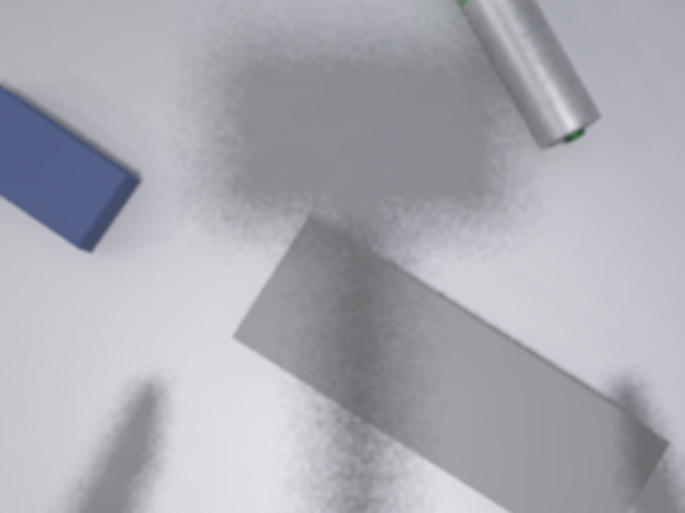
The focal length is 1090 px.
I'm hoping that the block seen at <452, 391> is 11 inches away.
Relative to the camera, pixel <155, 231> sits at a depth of 9.6 inches.
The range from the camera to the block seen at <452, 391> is 8.9 inches.
